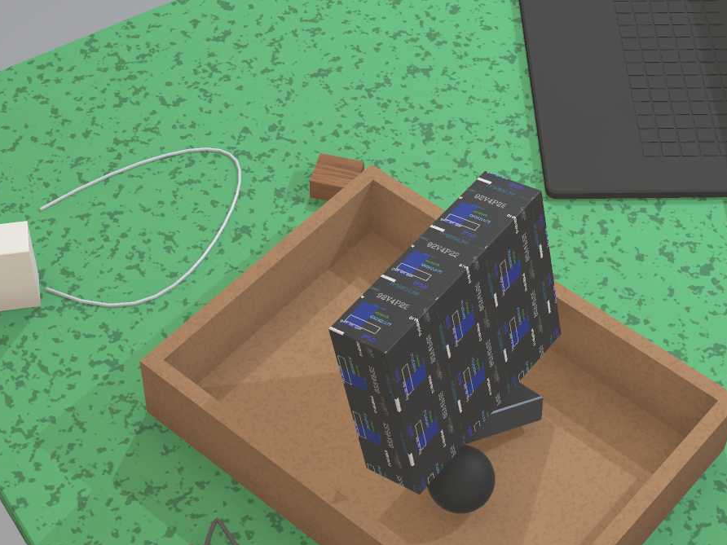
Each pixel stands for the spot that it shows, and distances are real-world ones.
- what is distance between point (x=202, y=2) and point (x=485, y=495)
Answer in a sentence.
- My estimate is 2.3ft.
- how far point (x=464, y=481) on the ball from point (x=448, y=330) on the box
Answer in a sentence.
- They're about 0.5ft apart.
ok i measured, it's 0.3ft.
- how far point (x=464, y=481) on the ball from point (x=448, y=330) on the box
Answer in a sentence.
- I get 0.3ft.
